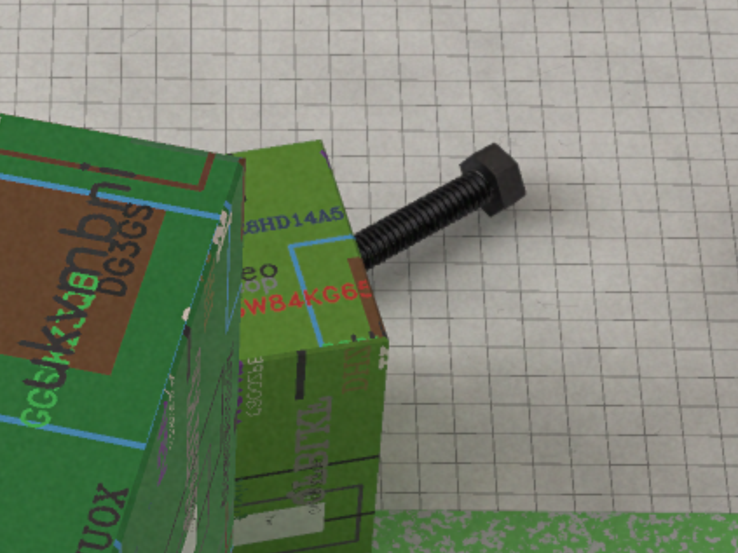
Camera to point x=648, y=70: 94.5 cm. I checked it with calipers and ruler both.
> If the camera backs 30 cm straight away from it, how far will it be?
124.5 cm
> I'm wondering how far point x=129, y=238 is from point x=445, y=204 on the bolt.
~38.5 cm
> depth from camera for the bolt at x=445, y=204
~89.4 cm
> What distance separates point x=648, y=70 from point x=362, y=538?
~17.9 cm
